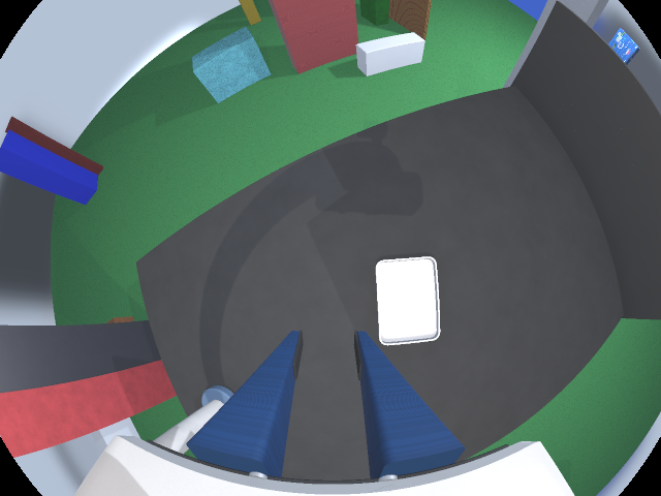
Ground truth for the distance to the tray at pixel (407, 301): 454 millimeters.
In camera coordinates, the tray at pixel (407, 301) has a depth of 454 millimeters.
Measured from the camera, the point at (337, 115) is 1794 millimeters away.
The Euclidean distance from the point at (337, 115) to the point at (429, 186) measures 1646 millimeters.
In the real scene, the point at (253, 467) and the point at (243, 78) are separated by 2741 millimeters, point to point.
